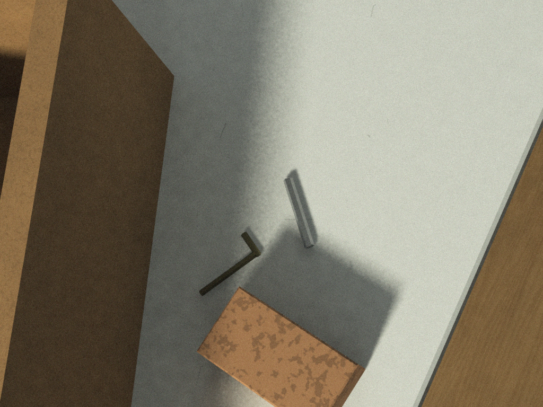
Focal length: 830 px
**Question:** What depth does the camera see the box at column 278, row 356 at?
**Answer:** 36.6 cm

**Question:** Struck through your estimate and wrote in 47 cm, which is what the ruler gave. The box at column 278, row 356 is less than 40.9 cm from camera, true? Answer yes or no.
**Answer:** No

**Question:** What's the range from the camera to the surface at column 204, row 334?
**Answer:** 52.1 cm

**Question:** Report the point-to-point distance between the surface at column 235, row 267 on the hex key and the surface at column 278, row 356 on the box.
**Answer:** 7.6 cm

